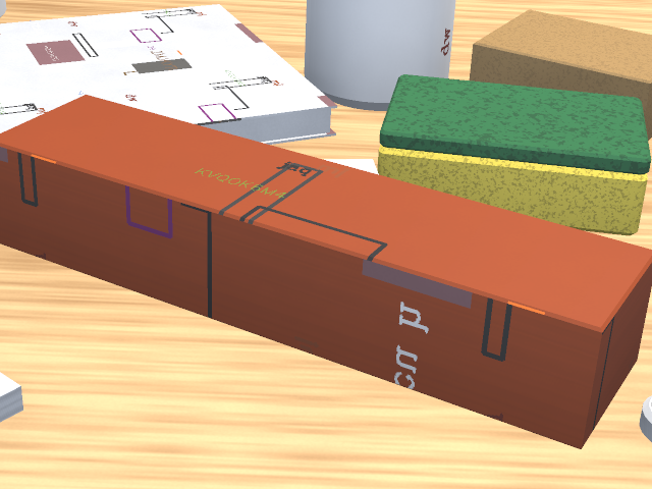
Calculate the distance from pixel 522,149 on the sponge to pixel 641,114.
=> 0.058 metres.
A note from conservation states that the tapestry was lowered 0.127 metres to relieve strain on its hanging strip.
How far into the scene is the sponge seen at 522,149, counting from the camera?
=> 0.401 metres.
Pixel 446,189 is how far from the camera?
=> 0.413 metres.
